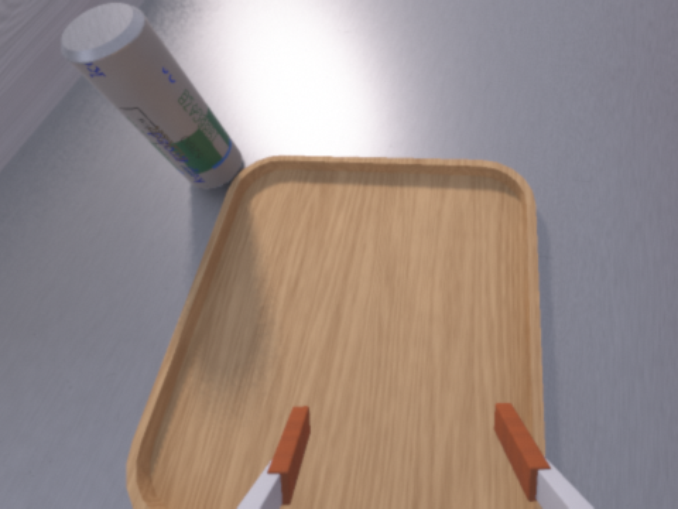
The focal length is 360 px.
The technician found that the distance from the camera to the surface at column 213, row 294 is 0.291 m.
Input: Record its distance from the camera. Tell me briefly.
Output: No need to estimate: it's 0.291 m.
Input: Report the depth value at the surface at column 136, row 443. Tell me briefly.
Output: That's 0.243 m.
